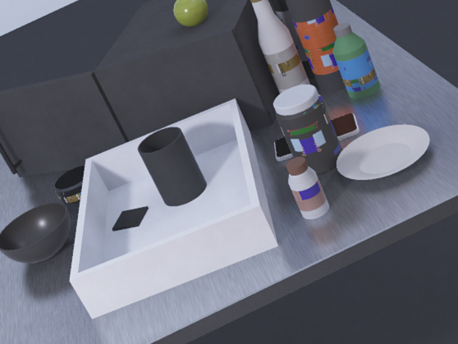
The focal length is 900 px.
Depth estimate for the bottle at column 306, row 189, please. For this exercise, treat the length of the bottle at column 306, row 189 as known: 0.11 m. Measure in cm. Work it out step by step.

Actual span = 11.0 cm, as given
Endpoints: (293, 158), (318, 217)
Span in the image = √((318 - 293)² + (217 - 158)²) = 64 px
Depth = focal length × actual span / span in the image = 900 × 11.0 / 64 = 154.7 cm
